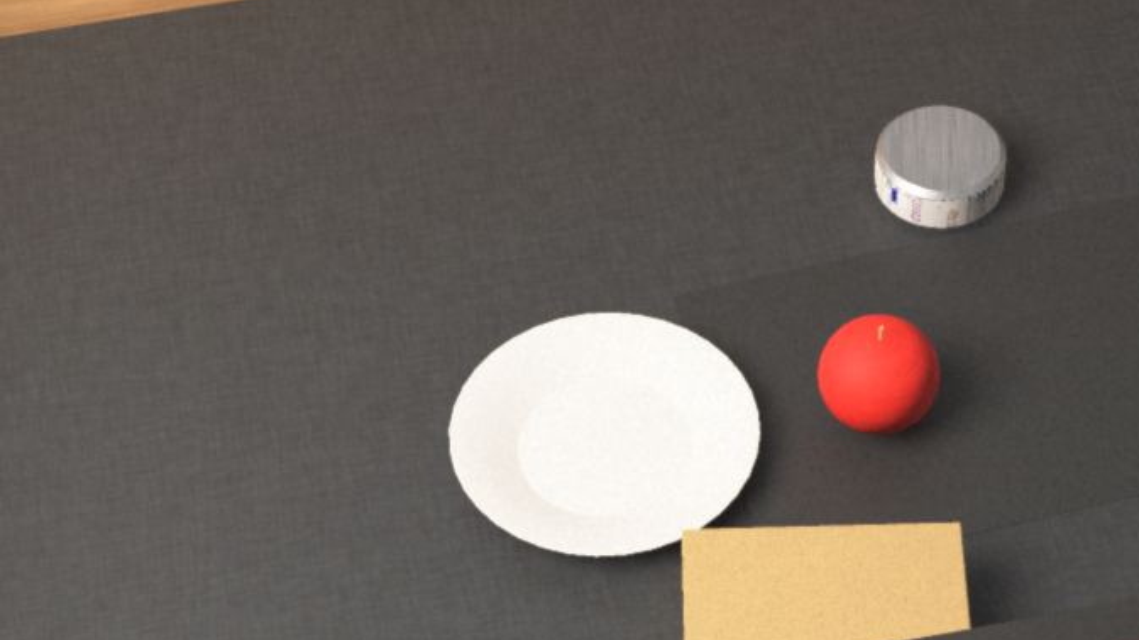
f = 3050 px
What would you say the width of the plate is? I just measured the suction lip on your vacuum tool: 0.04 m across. 0.19 m.
